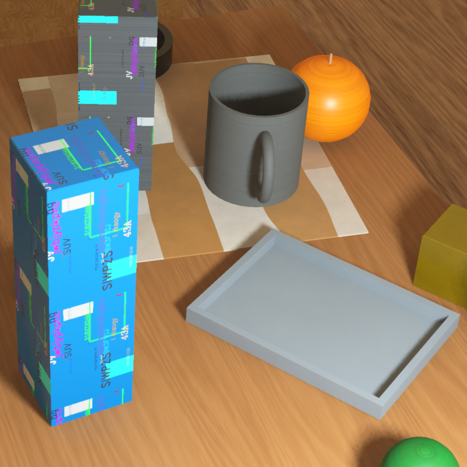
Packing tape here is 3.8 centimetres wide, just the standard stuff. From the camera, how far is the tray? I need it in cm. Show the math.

Physical span ≈ 17.8 cm
Edge pixels: (228, 269), (422, 368)
Span in the image = √((422 - 228)² + (368 - 269)²) = 218 px
Focal length ≈ 1400 px
Depth = focal length · physical span / span in the image = 1400 · 17.8 / 218 = 114.3 cm
